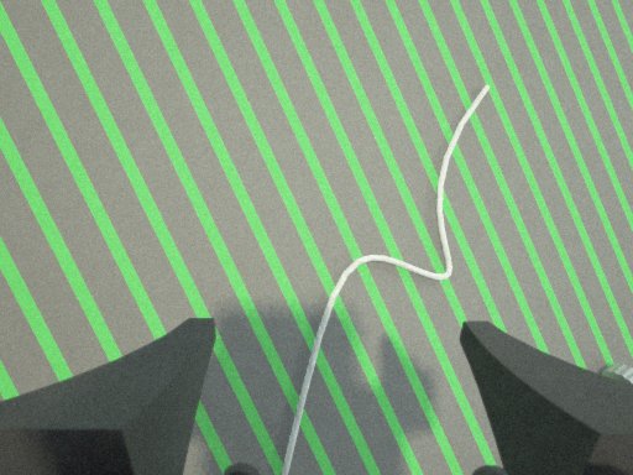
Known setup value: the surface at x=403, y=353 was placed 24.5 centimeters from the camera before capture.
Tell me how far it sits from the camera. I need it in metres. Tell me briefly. Seen from the camera, the surface at x=403, y=353 lies at a depth of 0.245 meters.
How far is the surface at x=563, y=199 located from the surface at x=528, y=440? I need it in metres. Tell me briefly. Taking depth into account, the surface at x=563, y=199 and the surface at x=528, y=440 are 0.263 meters apart.
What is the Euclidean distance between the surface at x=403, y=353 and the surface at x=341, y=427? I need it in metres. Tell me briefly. The straight-line distance between the surface at x=403, y=353 and the surface at x=341, y=427 is 0.059 meters.
